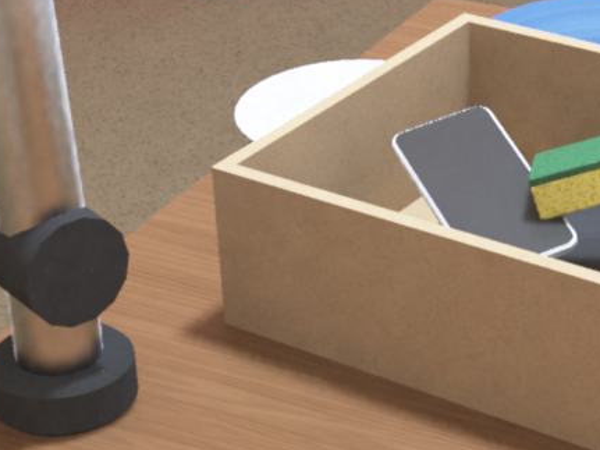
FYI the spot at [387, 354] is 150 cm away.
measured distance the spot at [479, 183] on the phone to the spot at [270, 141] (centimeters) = 14
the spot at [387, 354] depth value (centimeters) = 150
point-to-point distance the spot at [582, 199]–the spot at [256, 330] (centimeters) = 24
